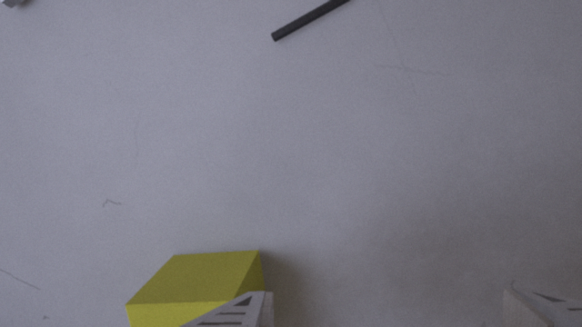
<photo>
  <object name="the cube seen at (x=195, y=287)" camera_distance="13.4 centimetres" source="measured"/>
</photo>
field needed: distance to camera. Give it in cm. 13.4 centimetres
